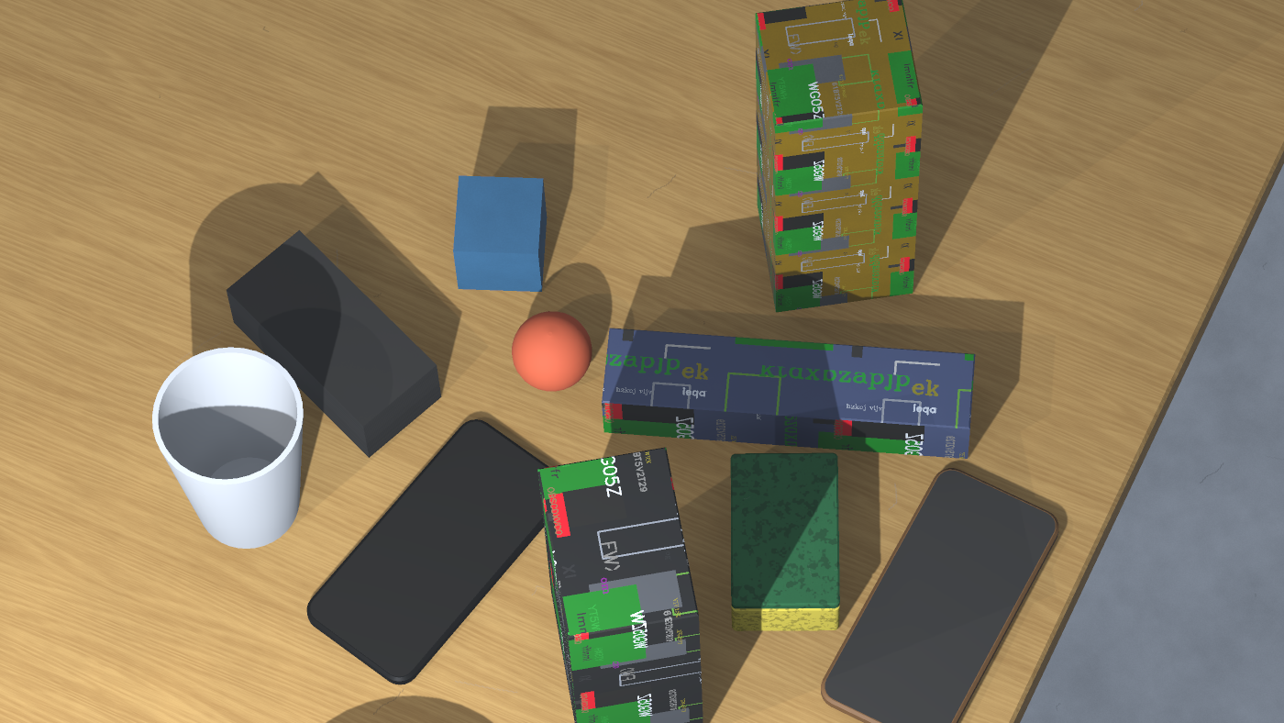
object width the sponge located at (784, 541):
6 cm.
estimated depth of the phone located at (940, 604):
257 cm.
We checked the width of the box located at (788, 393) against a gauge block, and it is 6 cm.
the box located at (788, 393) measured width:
6 cm.
